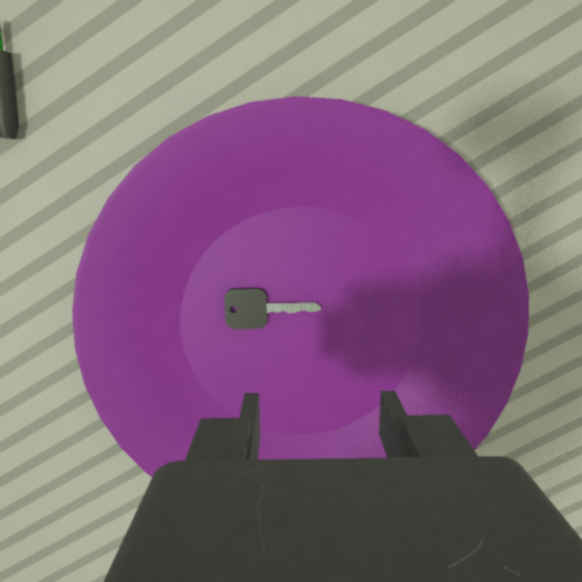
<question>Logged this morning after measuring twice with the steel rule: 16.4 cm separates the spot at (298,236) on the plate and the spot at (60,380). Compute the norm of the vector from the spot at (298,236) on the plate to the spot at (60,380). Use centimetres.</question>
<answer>Measured in 3D, the distance from the spot at (298,236) on the plate to the spot at (60,380) is 16.4 centimeters.</answer>
